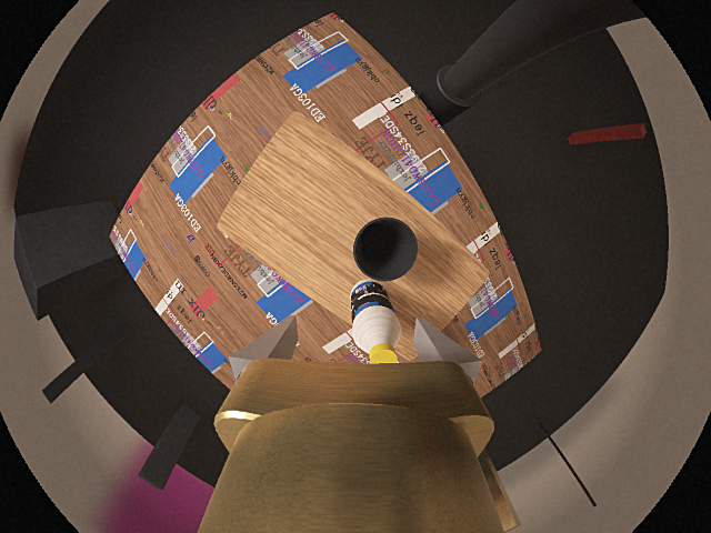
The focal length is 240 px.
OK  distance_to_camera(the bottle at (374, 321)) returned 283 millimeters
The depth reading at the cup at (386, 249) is 400 millimeters.
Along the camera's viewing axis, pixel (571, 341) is 1648 millimeters out.
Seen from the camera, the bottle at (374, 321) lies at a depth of 283 millimeters.
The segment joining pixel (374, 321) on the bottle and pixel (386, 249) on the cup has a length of 154 millimeters.
